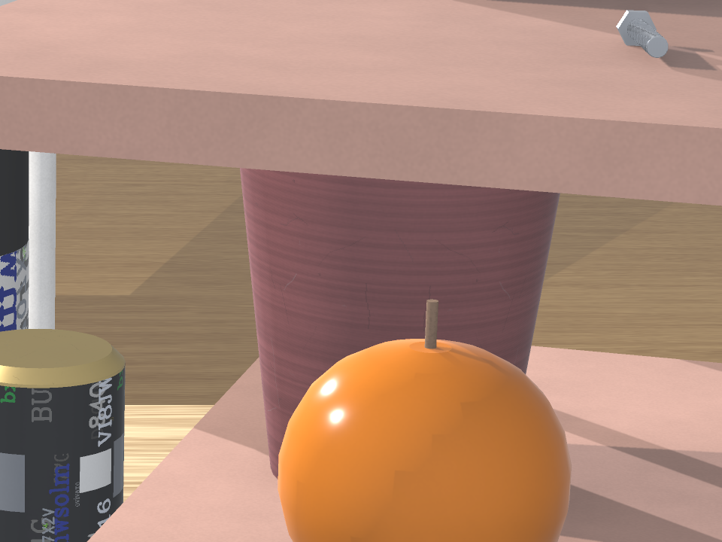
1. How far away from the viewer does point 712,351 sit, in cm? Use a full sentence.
The depth at point 712,351 is 369.9 centimetres.
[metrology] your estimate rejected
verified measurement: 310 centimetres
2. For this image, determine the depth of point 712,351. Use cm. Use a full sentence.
The range from the camera to point 712,351 is 310 centimetres.
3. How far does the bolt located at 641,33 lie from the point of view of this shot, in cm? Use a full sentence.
In camera coordinates, the bolt located at 641,33 has a depth of 36.2 centimetres.
